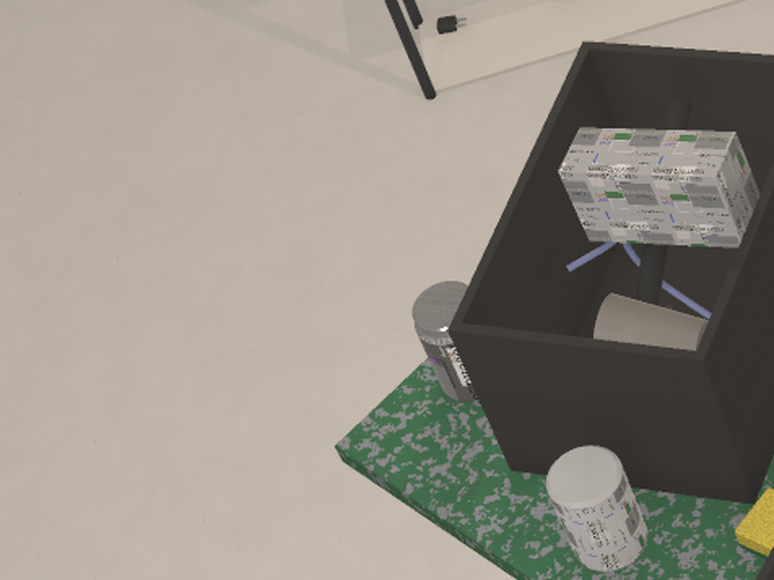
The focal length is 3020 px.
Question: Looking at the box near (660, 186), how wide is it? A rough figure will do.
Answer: 0.1 metres

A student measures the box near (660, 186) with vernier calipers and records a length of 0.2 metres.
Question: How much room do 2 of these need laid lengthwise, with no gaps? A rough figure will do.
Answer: 0.4 metres

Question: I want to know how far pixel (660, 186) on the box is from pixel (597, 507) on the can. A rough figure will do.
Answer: 0.3 metres

